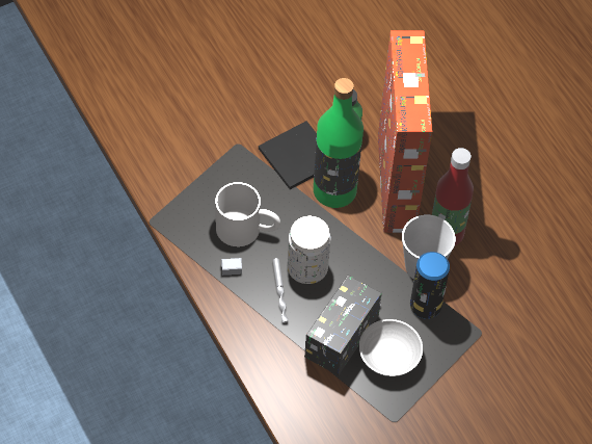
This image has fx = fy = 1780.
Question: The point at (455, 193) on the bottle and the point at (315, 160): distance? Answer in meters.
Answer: 0.25m.

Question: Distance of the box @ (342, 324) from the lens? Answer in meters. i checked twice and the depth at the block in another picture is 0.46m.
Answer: 2.86m.

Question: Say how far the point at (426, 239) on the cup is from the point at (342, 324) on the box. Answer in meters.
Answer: 0.24m.

